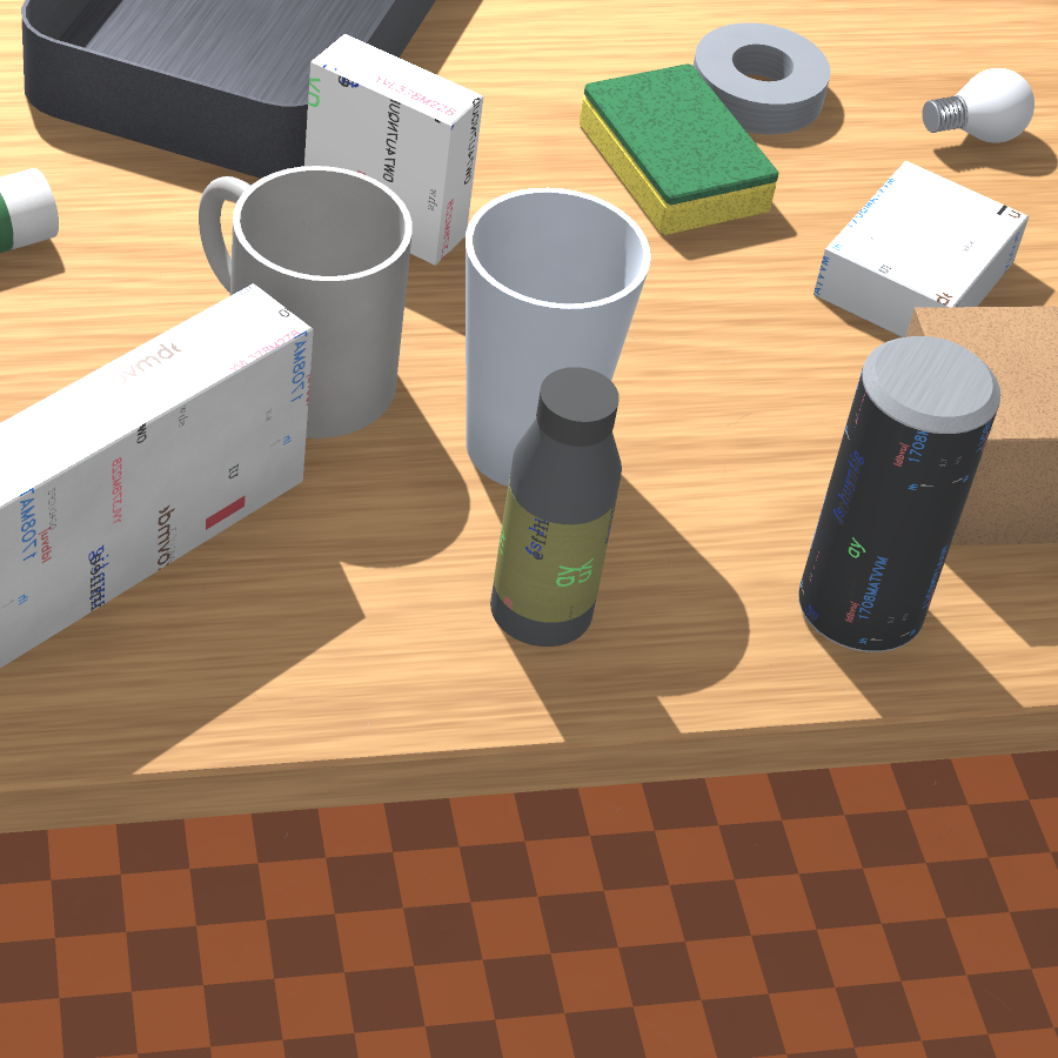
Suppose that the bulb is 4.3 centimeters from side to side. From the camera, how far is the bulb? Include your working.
Actual size = 4.3 cm (your figure)
Edge pixels: (953, 129), (1030, 87)
Apparent size = sqrt((1030 - 953)^2 + (129 - 87)^2) = 88 px
Focal length ≈ 2470 px
Depth = focal length * actual size / apparent size = 2470 * 4.3 / 88 = 120.7 cm
